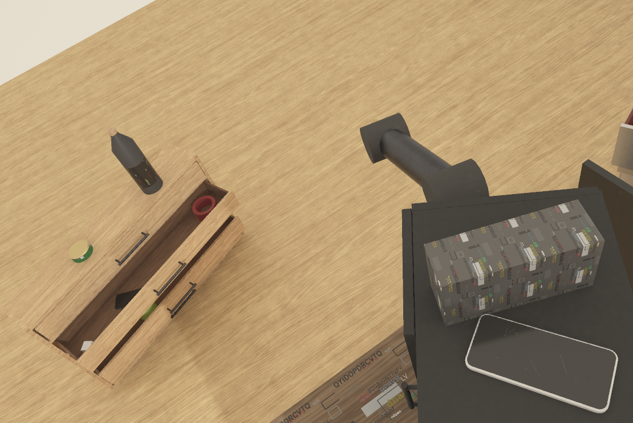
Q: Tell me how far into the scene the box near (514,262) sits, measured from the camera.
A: 58.3 centimetres
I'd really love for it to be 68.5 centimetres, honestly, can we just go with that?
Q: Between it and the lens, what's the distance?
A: 58.3 centimetres
